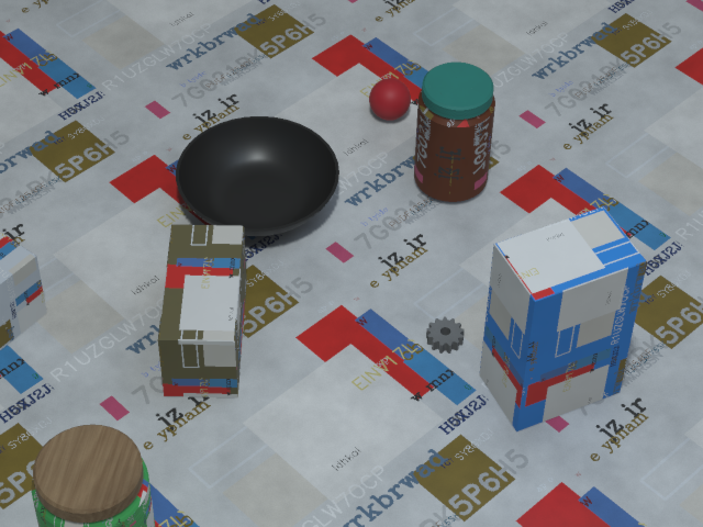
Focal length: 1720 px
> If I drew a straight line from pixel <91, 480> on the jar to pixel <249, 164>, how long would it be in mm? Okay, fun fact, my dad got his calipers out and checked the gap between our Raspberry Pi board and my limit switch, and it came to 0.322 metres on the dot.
490
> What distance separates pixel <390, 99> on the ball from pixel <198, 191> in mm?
206
